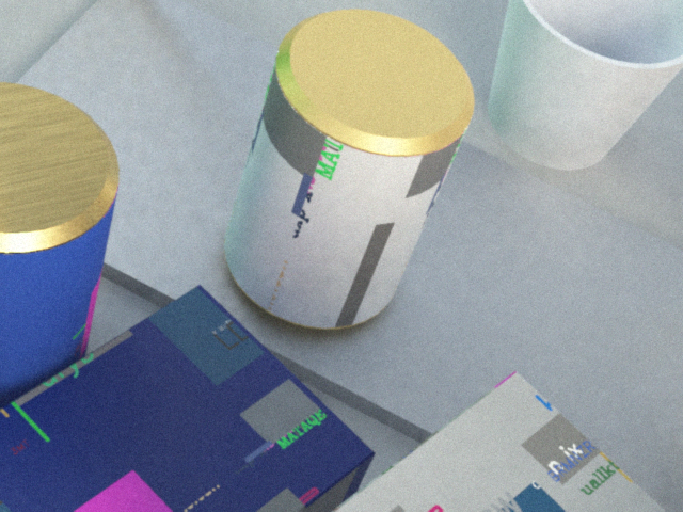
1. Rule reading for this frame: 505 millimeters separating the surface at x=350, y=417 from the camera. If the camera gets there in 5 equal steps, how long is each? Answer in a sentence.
Going by the figure you gave, it's 101 millimeters.
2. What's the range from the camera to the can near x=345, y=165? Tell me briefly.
450 millimeters from the camera.
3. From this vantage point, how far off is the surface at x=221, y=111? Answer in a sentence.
The camera is 573 millimeters from the surface at x=221, y=111.
